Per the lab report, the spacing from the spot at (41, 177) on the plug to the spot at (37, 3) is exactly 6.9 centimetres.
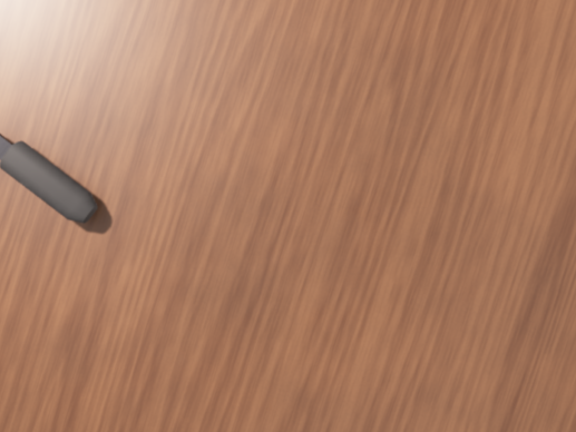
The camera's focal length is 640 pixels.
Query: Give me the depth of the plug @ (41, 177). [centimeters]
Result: 23.8 centimetres
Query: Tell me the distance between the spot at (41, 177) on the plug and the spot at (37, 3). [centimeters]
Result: 6.9 centimetres
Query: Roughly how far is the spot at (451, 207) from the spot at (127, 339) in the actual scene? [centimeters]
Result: 13.7 centimetres
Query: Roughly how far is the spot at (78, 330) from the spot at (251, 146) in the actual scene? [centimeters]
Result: 10 centimetres
